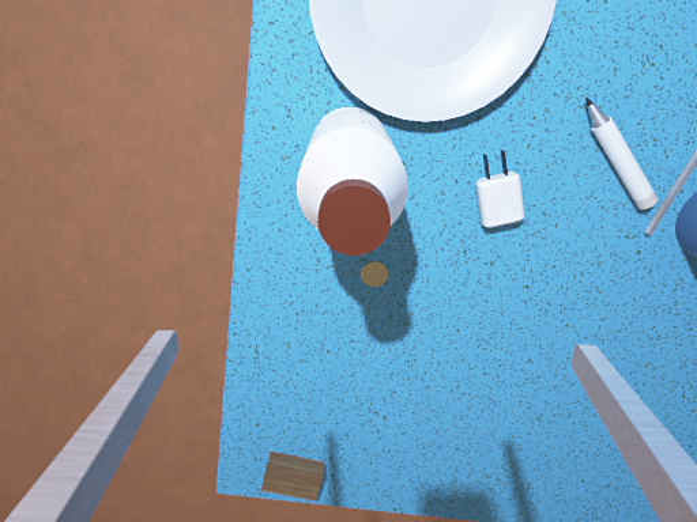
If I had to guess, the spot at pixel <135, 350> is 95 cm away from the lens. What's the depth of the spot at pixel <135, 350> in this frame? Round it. approx. 124 cm
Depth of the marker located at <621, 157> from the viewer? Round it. approx. 37 cm
